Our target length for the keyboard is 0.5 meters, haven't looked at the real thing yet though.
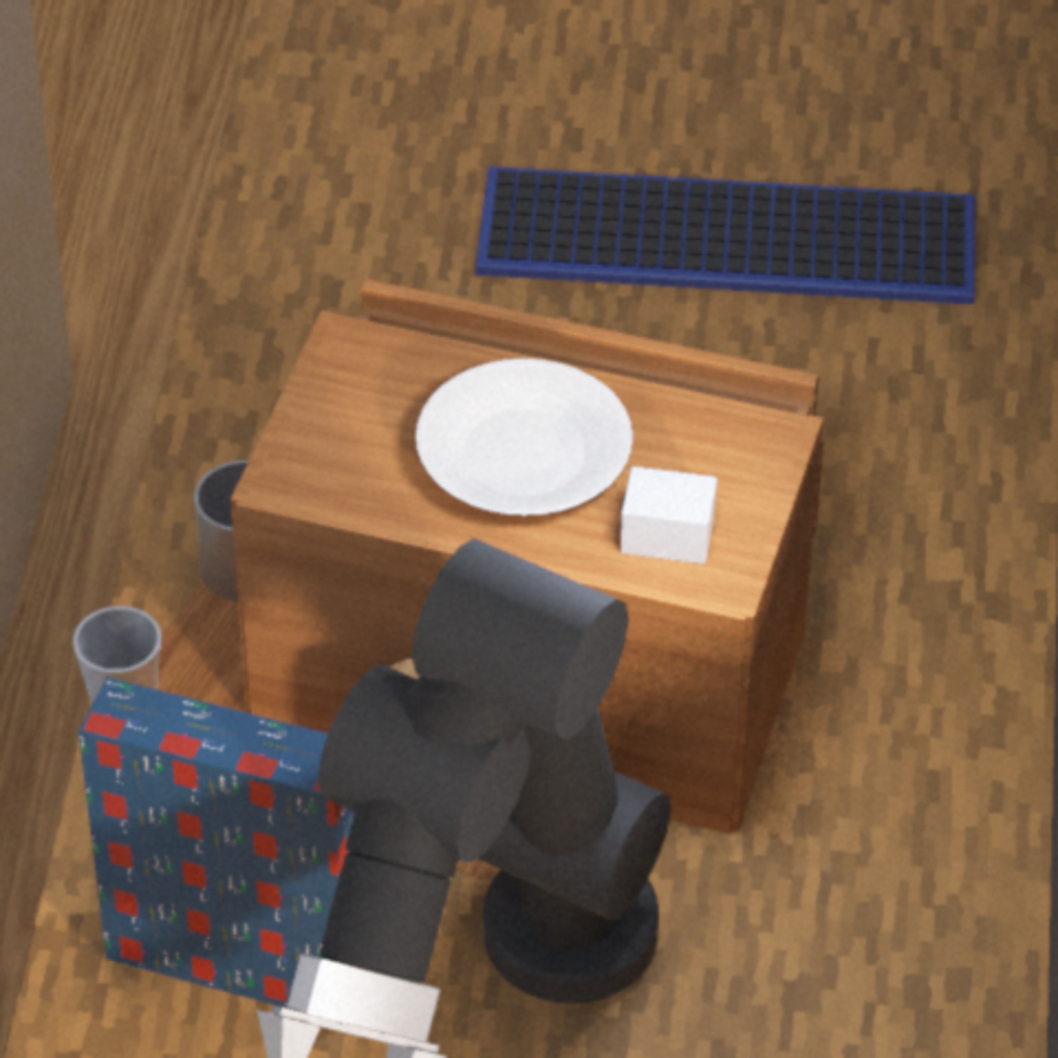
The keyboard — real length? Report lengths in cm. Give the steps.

Distance ~ 346.7 cm
Endpoints: (481, 220), (972, 249)
Span in pixels = sqrt((972 - 481)**2 + (249 - 220)**2) = 492 px
Focal length ~ 3950 px
True span = distance * span in pixels / focal length = 346.7 * 492 / 3950 = 43.2 cm
